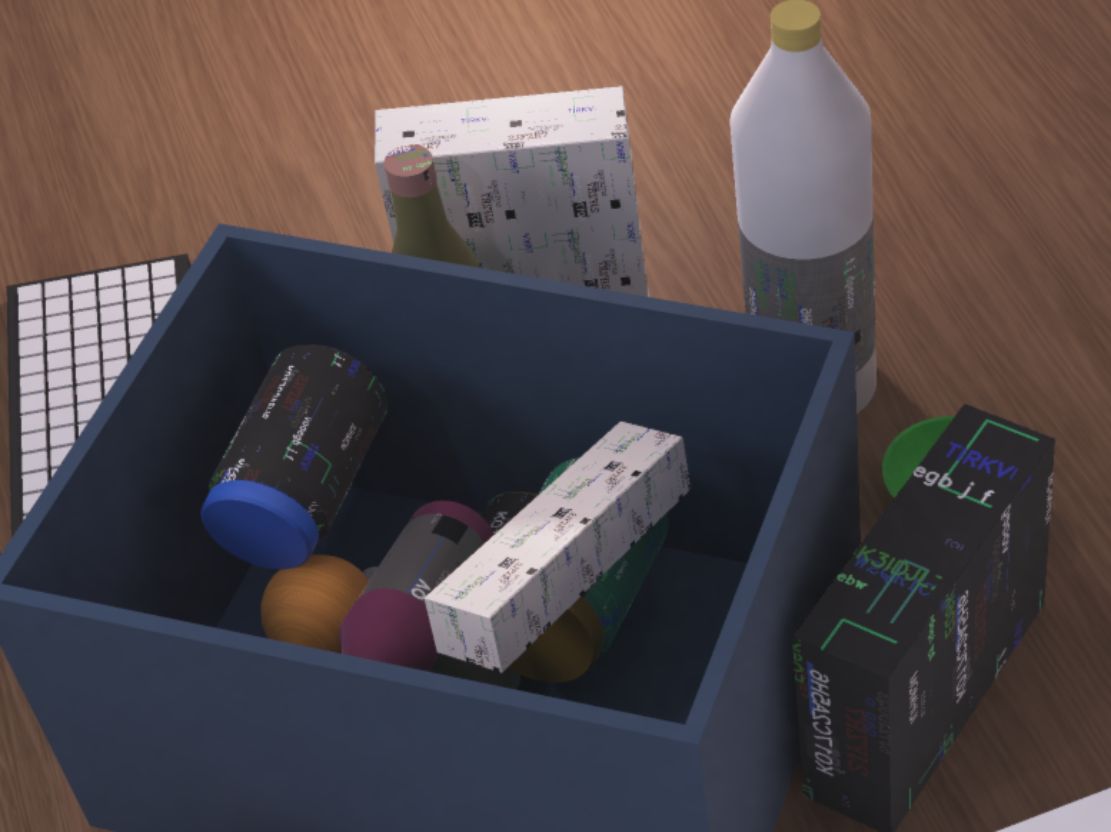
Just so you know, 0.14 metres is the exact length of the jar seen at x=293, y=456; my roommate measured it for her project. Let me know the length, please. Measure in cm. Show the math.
Physical span: about 14.0 cm (your figure)
There's nothing to calculate: the length is 14.0 cm.
